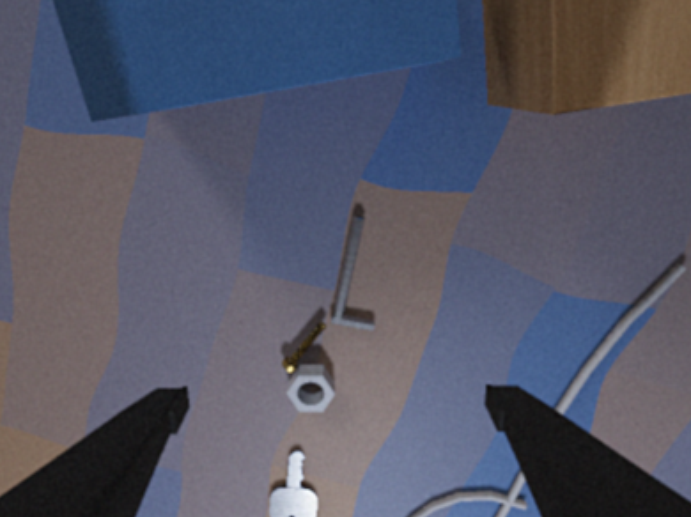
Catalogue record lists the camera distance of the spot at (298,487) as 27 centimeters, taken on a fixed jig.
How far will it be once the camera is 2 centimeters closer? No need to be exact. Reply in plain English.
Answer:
It works out to 25 centimeters.
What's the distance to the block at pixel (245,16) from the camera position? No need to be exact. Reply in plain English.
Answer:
The depth is 15 centimeters.
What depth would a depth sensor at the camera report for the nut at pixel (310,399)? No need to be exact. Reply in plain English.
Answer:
25 centimeters.
